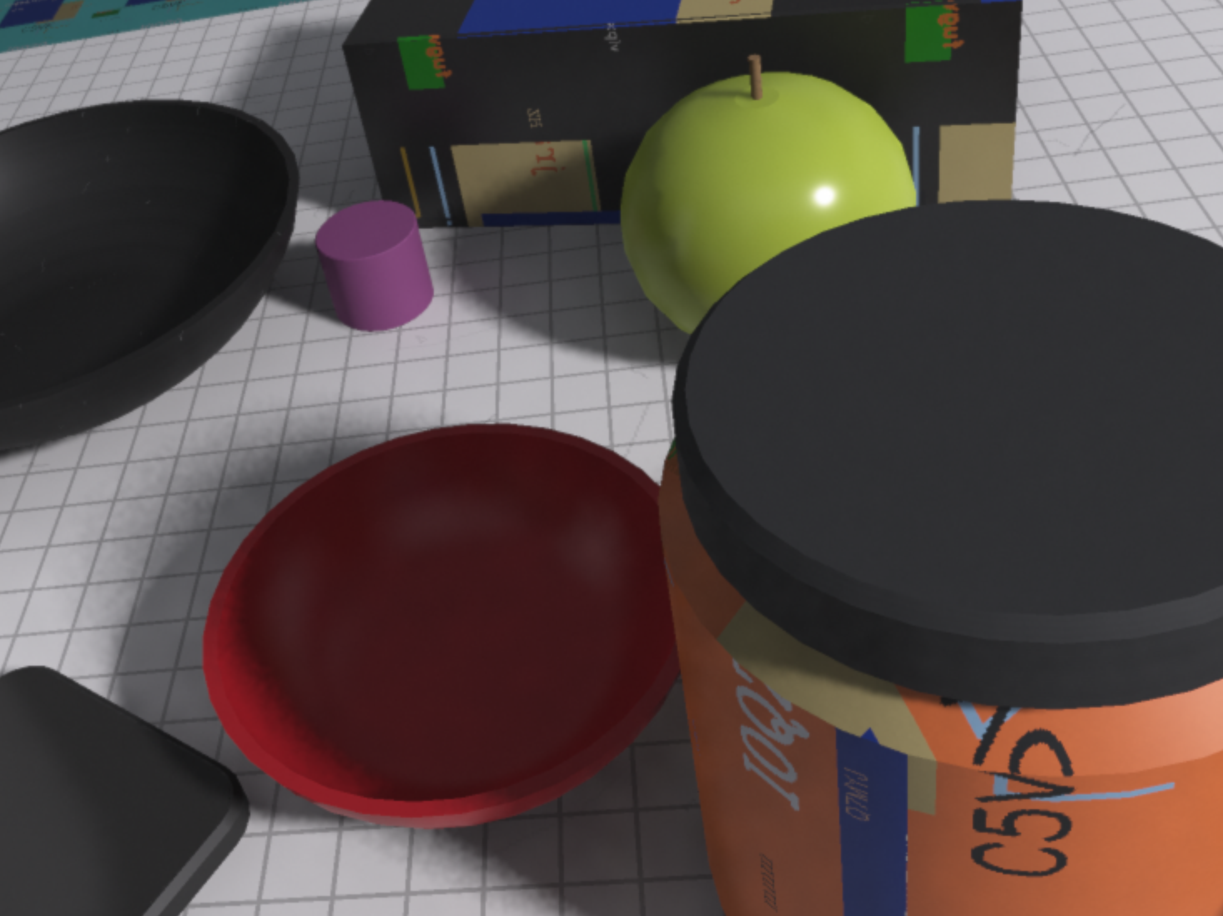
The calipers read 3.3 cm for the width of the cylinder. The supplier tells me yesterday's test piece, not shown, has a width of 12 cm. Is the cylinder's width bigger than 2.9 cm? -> Yes.
